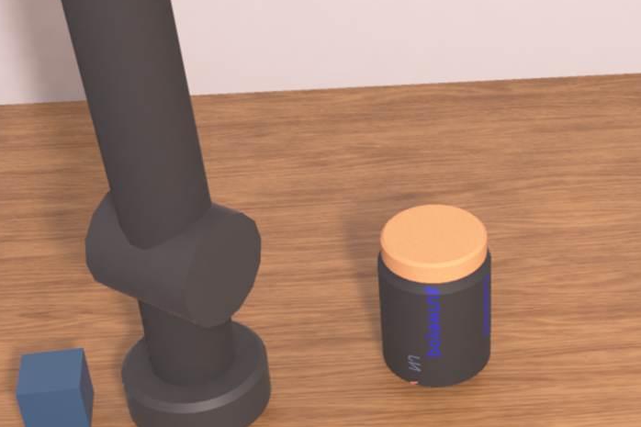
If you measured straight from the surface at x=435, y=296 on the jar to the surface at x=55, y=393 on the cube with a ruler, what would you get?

23.7 centimetres

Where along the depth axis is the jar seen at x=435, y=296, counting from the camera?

78 centimetres

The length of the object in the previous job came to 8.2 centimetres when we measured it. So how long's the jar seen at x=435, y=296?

11.4 centimetres

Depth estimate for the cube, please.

78.7 centimetres

